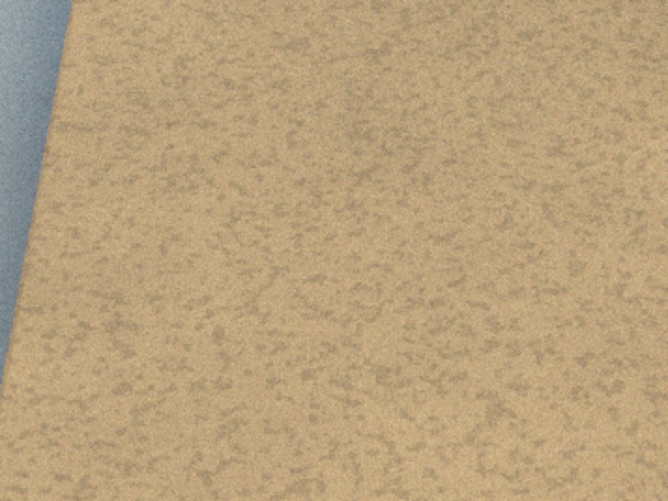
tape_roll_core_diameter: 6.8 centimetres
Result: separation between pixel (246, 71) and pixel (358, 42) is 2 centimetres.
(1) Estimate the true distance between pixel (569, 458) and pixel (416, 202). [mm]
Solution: 60 millimeters
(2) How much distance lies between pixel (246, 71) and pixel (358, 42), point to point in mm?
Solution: 20 millimeters
